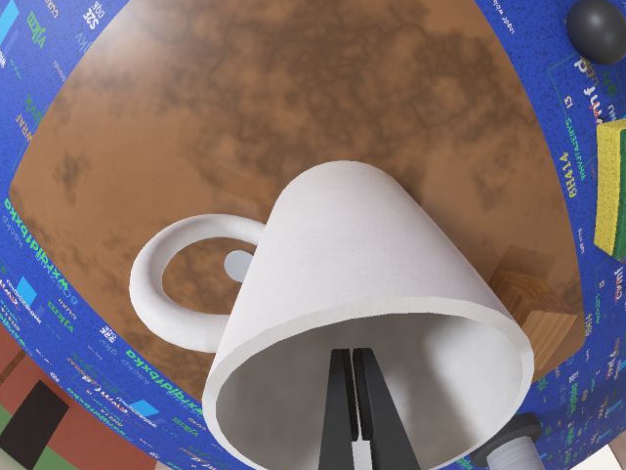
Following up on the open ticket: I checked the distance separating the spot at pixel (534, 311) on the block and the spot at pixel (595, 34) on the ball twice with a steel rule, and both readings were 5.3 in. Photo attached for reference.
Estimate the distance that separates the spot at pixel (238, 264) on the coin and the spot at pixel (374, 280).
I get 4.7 in.
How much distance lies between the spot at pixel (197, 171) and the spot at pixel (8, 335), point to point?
It comes to 87.6 in.
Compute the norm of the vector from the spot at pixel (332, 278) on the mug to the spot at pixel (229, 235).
I get 3.1 in.
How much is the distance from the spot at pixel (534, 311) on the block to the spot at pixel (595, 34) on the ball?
I get 5.3 in.
